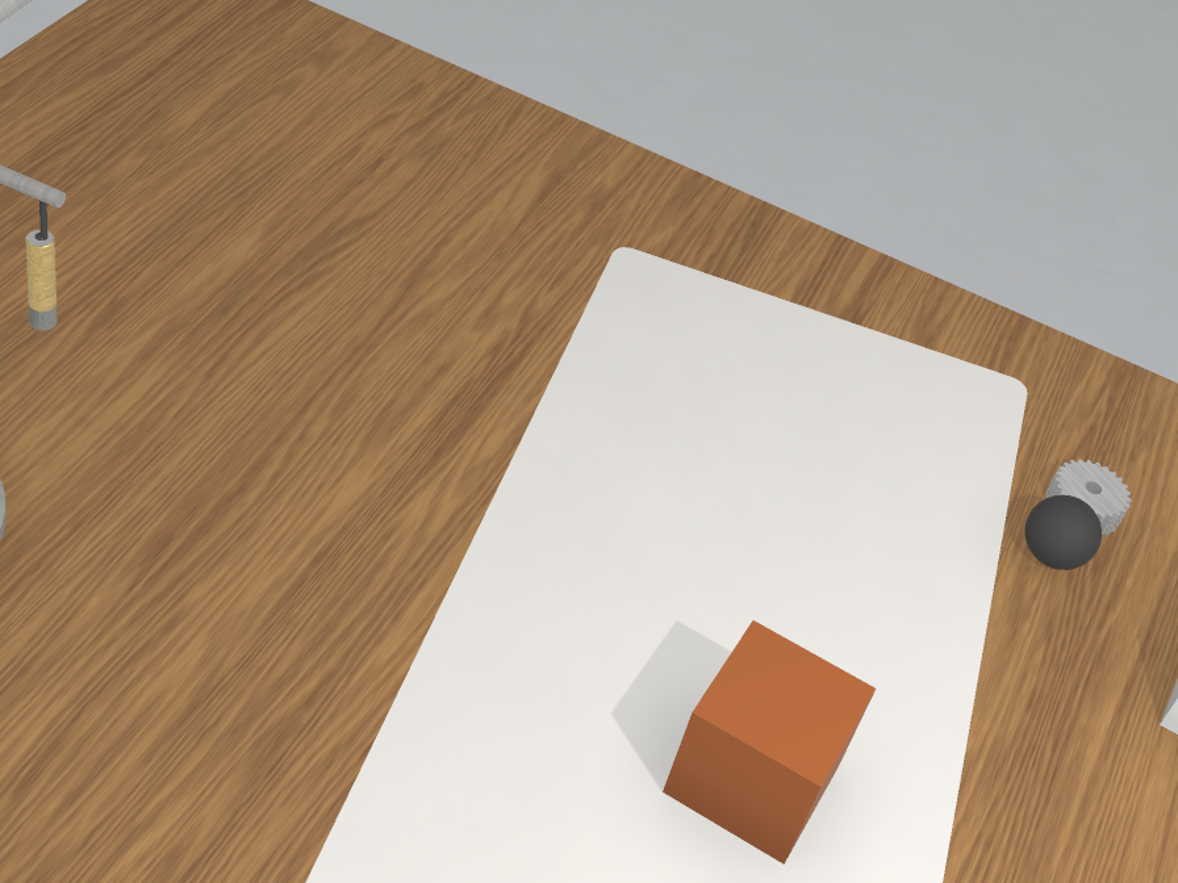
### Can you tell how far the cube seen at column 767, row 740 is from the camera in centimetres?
about 76.9 centimetres

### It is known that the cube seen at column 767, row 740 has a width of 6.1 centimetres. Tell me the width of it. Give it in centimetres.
6.1 centimetres

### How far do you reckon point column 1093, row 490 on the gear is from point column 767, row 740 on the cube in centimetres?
about 30.1 centimetres

